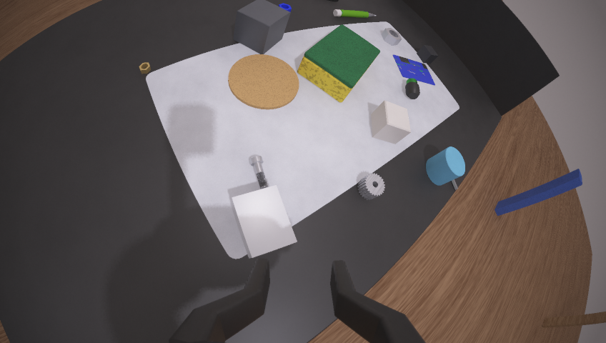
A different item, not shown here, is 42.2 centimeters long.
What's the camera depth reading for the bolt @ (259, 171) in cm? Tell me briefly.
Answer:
Maybe 22.7 centimeters.
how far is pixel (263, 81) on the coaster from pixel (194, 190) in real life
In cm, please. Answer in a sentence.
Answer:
I'd say 14.7 centimeters.
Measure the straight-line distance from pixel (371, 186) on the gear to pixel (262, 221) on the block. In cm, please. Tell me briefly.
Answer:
Straight line: 12.1 centimeters.
